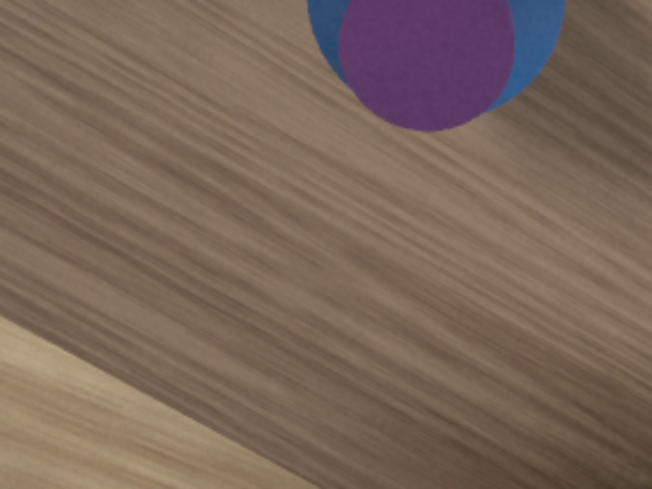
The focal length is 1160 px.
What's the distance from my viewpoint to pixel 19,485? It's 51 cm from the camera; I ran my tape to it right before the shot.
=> 51 cm.
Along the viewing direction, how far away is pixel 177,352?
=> 46.9 cm.
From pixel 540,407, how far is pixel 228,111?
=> 16.8 cm.
